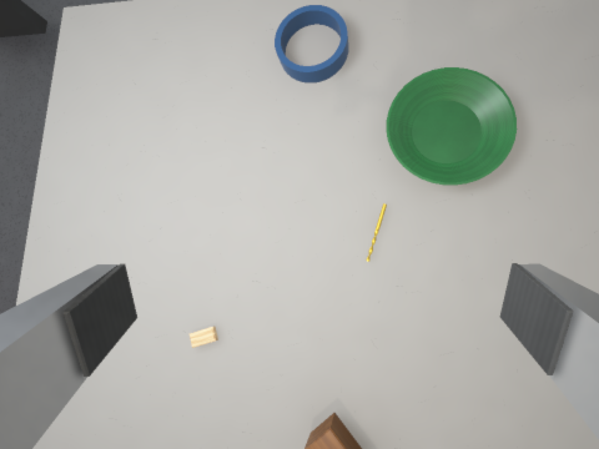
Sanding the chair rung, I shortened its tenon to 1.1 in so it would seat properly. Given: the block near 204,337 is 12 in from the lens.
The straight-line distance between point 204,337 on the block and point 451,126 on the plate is 11.4 in.
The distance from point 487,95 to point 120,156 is 14.1 in.
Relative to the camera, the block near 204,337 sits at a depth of 12 in.
